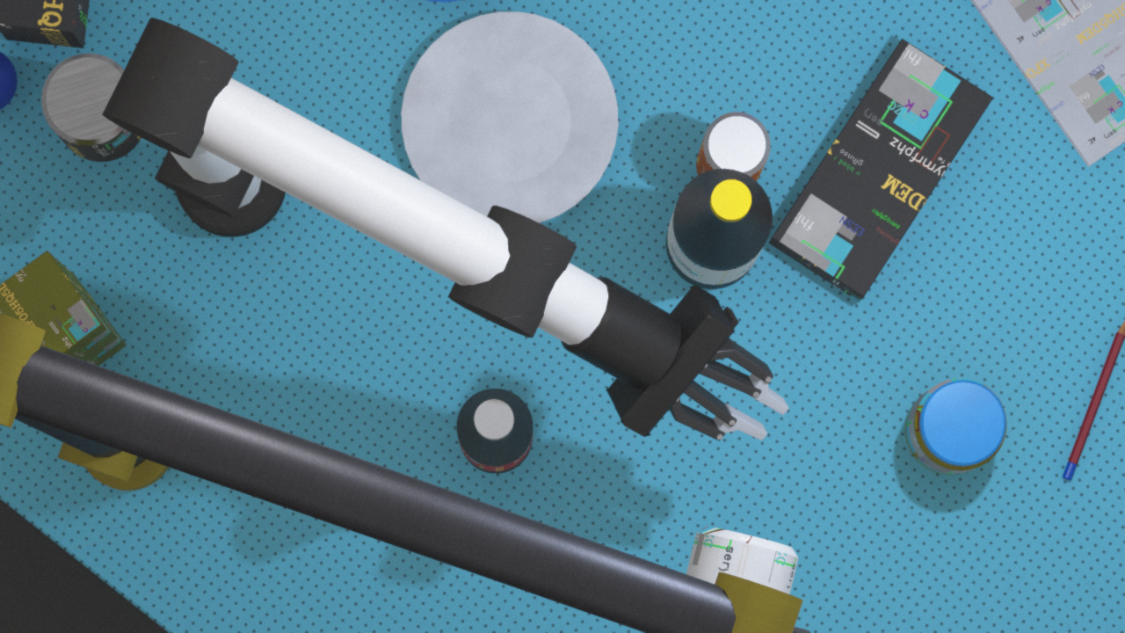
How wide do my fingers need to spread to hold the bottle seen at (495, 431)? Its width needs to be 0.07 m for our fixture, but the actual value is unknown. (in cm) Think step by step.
Distance ~ 306.2 cm
Edges: (457, 431), (533, 431)
Apparent size = 533 - 457 = 76 px
Focal length ~ 3940 px
Physical size = distance * apparent size / focal length = 306.2 * 76 / 3940 = 5.9 cm
